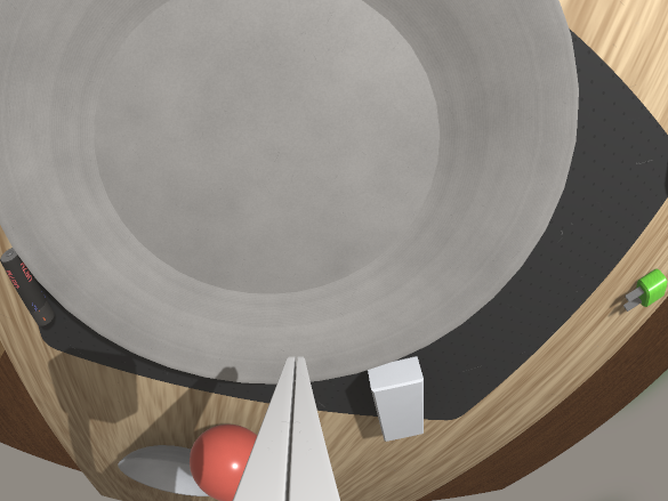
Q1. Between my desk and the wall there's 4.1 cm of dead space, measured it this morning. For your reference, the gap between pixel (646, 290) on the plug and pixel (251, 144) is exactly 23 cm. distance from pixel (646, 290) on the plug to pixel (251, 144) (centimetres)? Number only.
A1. 23

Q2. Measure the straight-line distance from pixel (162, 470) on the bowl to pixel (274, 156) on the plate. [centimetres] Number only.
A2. 31.4

